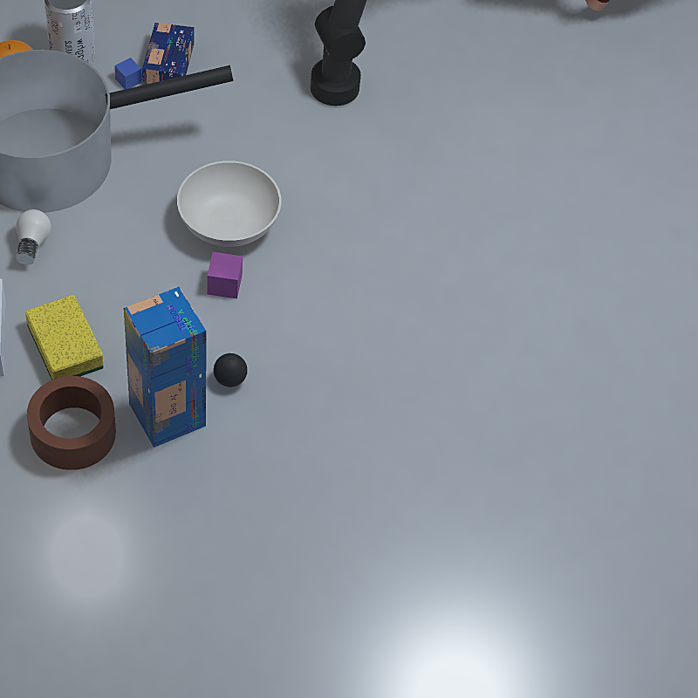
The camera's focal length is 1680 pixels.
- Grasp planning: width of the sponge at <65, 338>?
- Maybe 0.07 meters.
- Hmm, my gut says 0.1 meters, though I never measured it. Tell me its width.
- 0.07 meters
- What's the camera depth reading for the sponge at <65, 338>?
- It's 2.13 meters away.
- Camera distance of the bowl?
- Looks like 2.29 meters.
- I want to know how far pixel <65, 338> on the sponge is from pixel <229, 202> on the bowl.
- Straight line: 0.33 meters.
